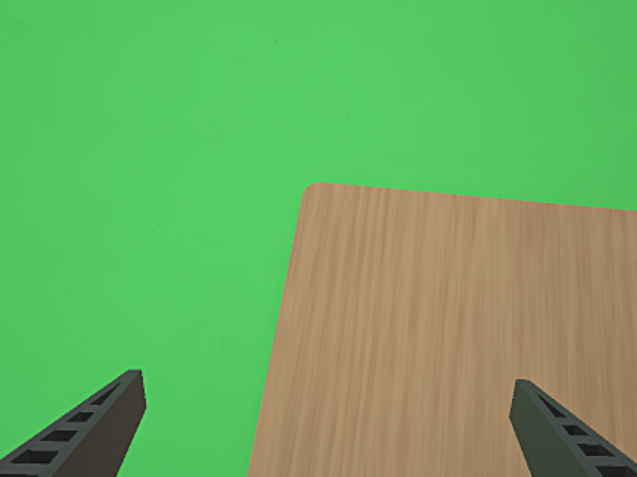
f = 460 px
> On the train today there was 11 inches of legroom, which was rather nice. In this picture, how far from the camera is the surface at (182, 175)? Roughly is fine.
11 inches
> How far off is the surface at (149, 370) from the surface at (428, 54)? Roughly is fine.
10 inches
